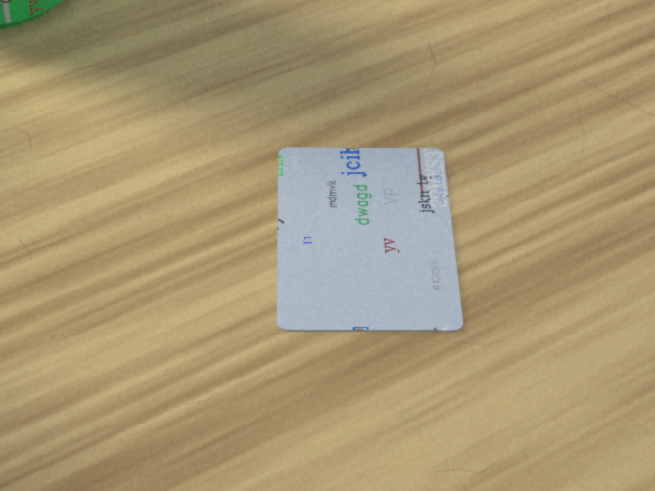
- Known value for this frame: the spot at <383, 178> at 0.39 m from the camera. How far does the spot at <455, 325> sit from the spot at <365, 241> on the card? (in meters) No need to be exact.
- 0.03 m.
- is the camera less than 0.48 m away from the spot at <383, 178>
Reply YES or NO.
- YES.
